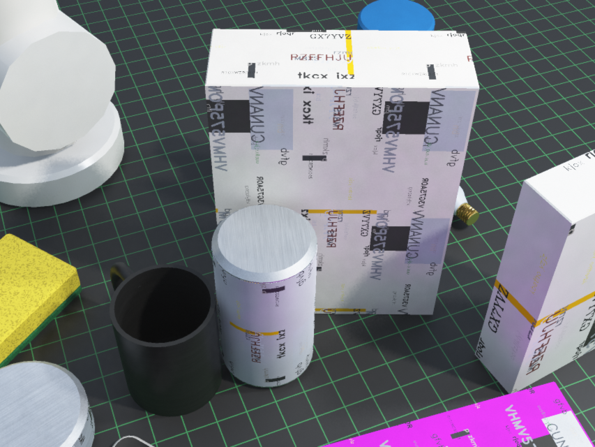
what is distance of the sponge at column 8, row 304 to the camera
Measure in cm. The sponge at column 8, row 304 is at a depth of 59.8 cm.
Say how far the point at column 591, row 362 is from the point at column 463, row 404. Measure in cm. The vector from the point at column 591, row 362 to the point at column 463, row 404 has a length of 10.3 cm.
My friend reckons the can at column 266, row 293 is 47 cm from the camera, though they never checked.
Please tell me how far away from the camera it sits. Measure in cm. In camera coordinates, the can at column 266, row 293 has a depth of 50.4 cm.
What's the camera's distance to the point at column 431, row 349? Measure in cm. The point at column 431, row 349 is at a depth of 60.7 cm.
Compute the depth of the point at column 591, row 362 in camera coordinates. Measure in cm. The z-distance from the camera to the point at column 591, row 362 is 60 cm.
